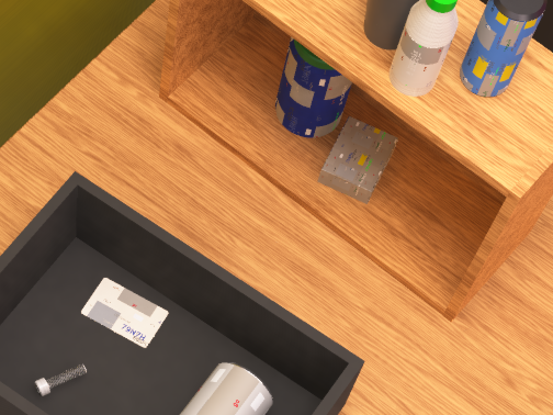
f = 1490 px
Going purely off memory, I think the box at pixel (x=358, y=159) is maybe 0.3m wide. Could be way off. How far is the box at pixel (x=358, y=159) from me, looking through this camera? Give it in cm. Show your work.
Real span ~ 6.5 cm
Opposite edges: (333, 147), (382, 171)
Span in pixels = sqrt((382 - 333)**2 + (171 - 147)**2) = 55 px
Depth = focal length * real span / span in pixels = 1490 * 6.5 / 55 = 176.1 cm
